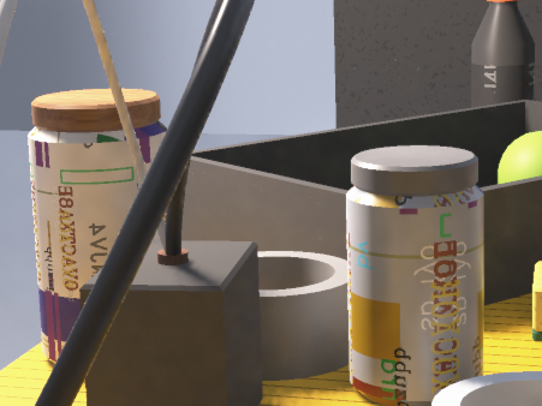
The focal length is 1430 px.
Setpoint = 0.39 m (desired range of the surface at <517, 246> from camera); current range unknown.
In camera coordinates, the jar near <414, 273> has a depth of 0.714 m.
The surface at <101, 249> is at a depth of 0.783 m.
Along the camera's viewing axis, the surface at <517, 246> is 0.924 m out.
